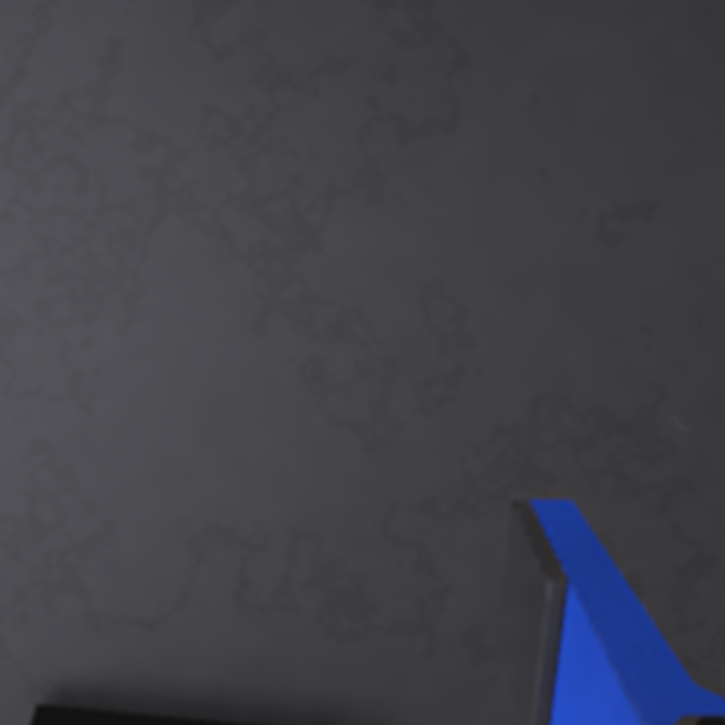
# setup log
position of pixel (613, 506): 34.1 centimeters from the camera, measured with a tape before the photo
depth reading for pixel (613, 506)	34.1 centimeters.
